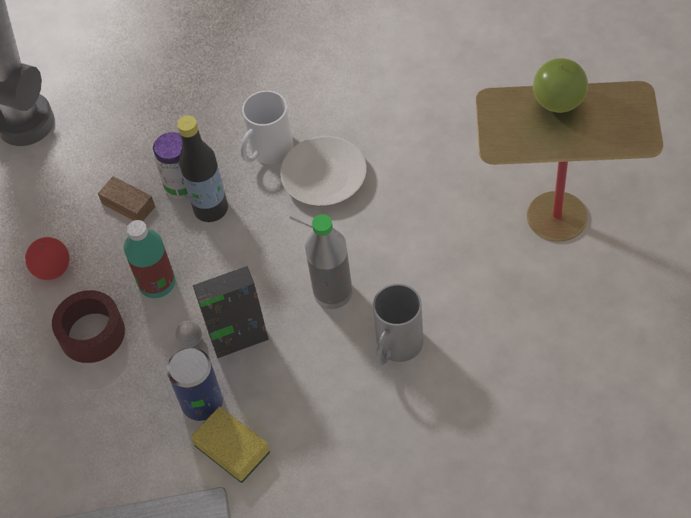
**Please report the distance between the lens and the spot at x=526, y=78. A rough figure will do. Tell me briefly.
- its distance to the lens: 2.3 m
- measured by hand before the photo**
The answer is 2.3 m.

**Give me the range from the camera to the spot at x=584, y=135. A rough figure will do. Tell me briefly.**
The camera is 1.9 m from the spot at x=584, y=135.

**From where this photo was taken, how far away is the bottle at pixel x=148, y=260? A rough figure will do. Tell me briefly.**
The depth is 2 m.

